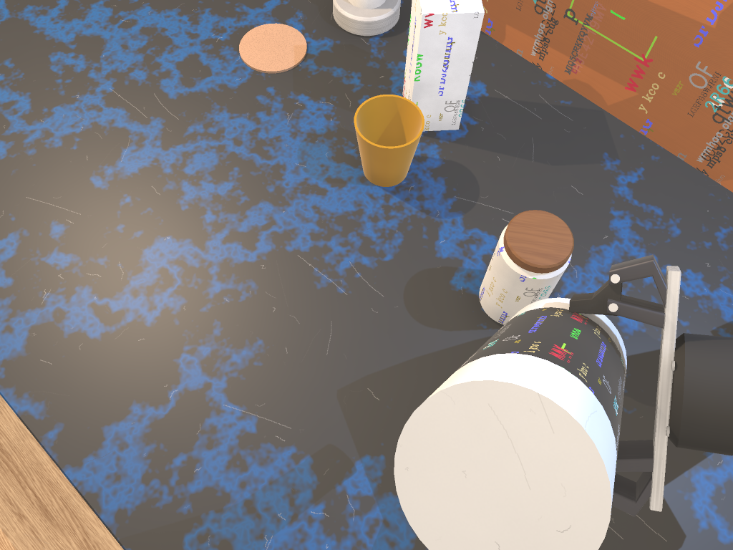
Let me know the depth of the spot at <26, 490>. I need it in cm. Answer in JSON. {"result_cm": 145.3}
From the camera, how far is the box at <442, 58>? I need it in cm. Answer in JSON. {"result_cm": 79.3}
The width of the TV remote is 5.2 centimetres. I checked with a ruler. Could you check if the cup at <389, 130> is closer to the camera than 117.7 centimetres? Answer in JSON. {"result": true}
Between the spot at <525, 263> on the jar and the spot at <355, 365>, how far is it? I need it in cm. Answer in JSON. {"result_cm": 22.9}
